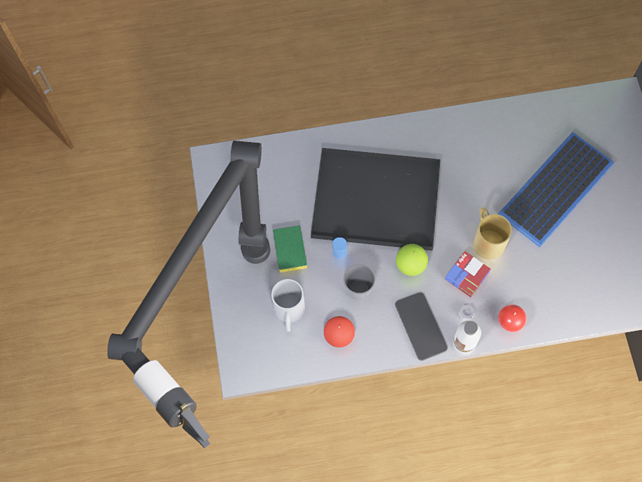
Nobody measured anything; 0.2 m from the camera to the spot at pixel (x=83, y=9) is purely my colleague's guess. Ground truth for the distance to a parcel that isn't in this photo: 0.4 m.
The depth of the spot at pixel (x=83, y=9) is 3.4 m.
